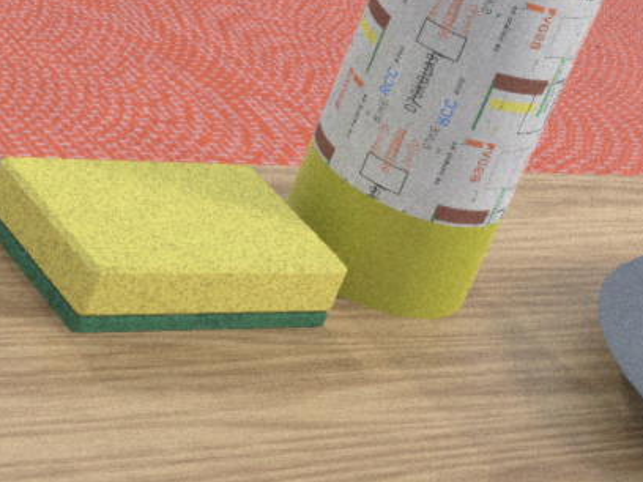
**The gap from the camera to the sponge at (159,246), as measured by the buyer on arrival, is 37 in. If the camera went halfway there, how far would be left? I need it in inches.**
18.5

